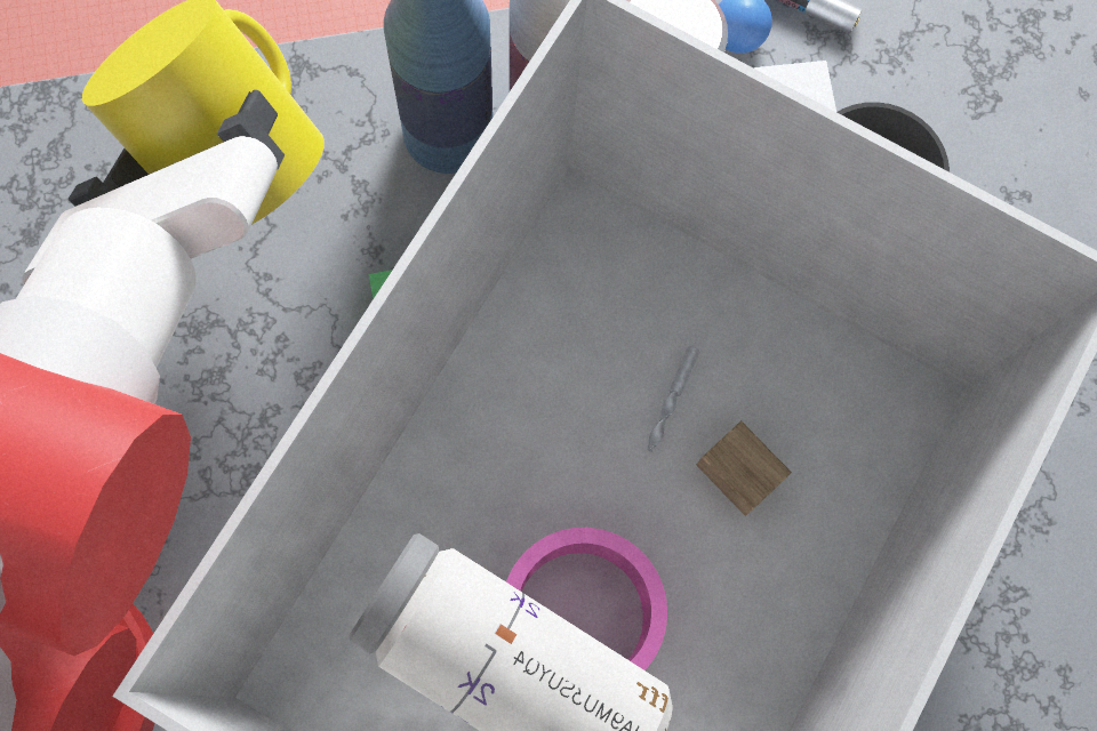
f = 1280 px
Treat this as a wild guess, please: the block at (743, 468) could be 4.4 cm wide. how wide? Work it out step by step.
Depth: about 76.8 cm
Edges: (718, 442), (767, 493)
Size in pixels = sqrt((767 - 718)^2 + (493 - 442)^2) = 71 px
Real size = depth * size in pixels / focal length = 76.8 * 71 / 1280 = 4.3 cm
